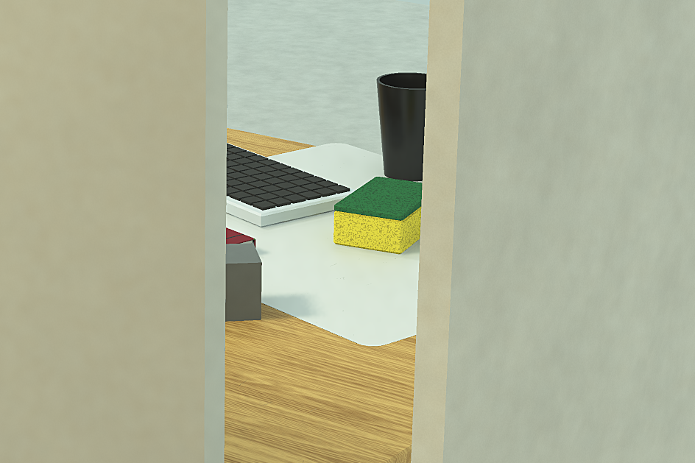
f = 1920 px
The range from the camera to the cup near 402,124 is 1989 millimetres.
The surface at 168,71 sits 1078 millimetres from the camera.
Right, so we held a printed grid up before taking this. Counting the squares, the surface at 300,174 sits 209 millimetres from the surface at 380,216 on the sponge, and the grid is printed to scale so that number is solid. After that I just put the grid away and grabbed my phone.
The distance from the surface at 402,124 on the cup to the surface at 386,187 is 151 millimetres.
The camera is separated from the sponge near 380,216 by 1781 millimetres.
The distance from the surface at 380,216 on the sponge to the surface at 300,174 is 209 millimetres.
